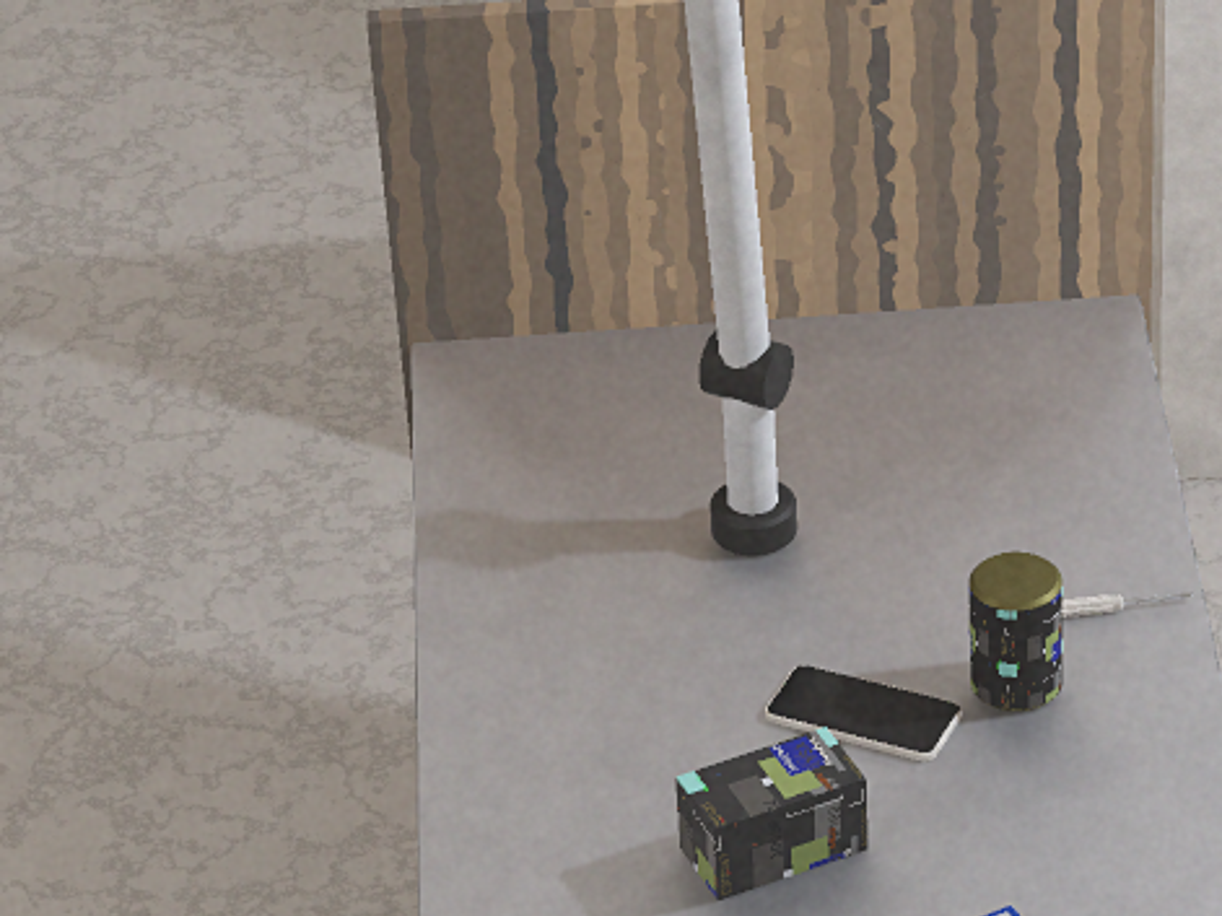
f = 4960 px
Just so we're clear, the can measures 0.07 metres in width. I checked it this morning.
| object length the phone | 0.14 metres |
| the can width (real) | 0.07 metres |
